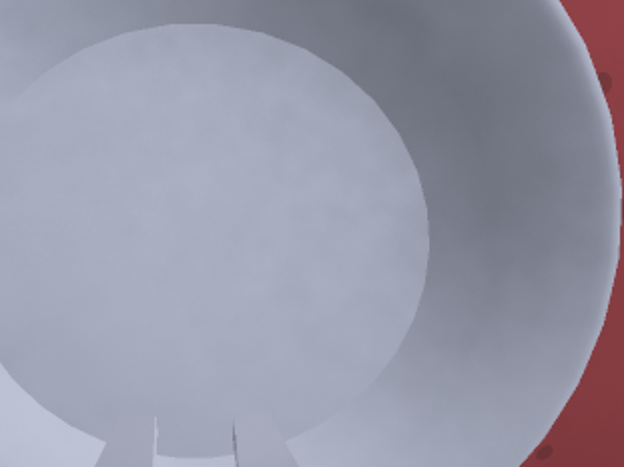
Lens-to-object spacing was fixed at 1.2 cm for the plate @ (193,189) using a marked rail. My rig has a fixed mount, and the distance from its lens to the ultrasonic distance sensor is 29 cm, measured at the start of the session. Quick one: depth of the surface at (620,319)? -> Around 20.4 cm
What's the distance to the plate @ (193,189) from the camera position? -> About 16.4 cm, going by the photo. Is 1.2 cm a typo?
